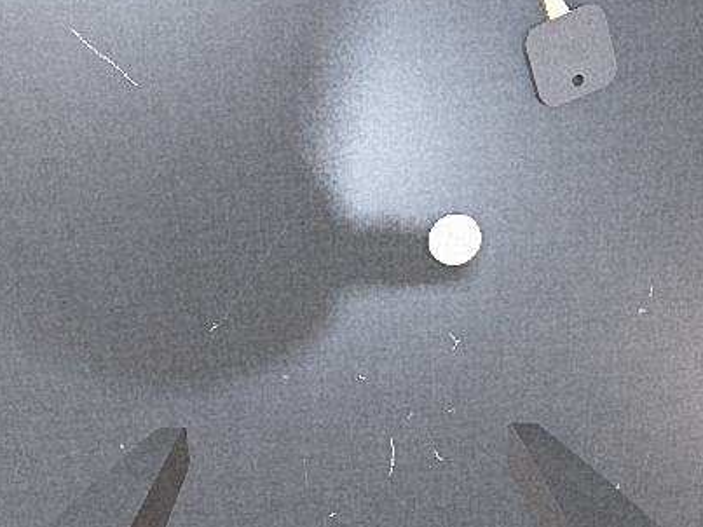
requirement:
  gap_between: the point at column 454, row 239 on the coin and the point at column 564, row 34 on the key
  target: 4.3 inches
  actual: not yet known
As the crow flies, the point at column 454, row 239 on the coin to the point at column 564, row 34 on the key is 3.1 inches.
